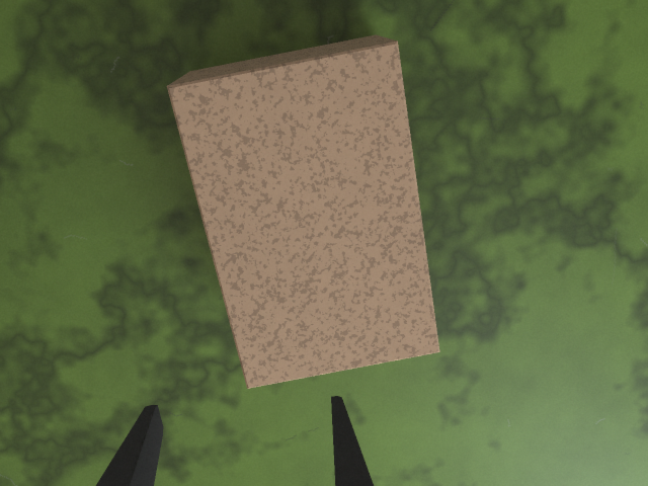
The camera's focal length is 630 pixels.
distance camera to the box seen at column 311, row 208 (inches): 9.1
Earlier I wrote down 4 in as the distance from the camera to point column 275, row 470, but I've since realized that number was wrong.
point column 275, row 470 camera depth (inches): 13.4
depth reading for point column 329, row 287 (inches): 9.5
